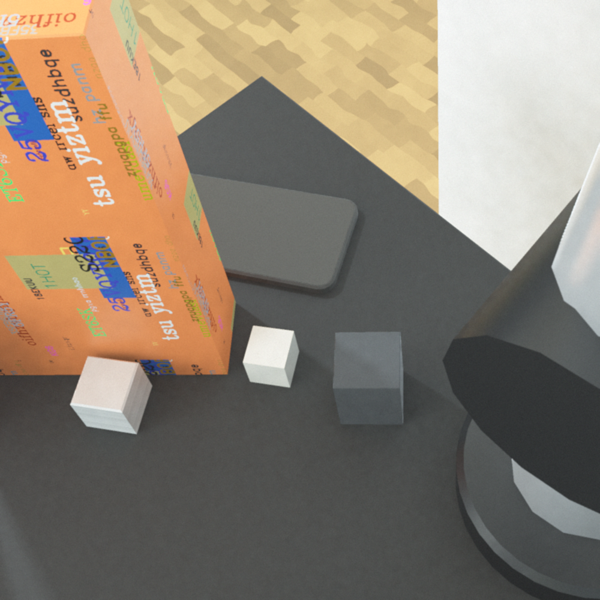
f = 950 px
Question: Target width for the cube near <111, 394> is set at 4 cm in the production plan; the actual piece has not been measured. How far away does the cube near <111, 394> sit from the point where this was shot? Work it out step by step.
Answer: Physical size: about 4.4 cm
Edge pixels: (78, 383), (145, 405)
Size in pixels = sqrt((145 - 78)^2 + (405 - 383)^2) = 71 px
Distance from the camera = focal length * physical size / size in pixels = 950 * 4.4 / 71 = 58.9 cm
